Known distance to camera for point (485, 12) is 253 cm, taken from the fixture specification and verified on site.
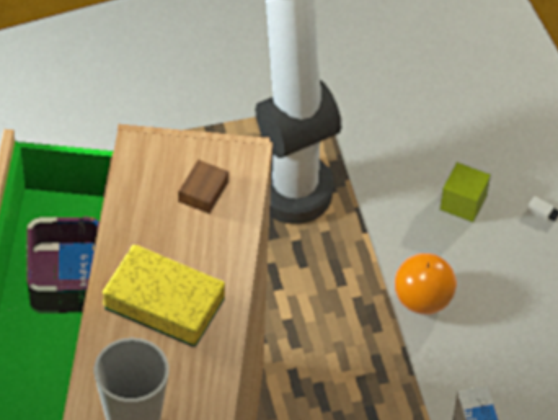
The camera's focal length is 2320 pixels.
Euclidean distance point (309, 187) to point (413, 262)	14 cm
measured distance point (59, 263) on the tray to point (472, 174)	53 cm
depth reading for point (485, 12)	253 cm
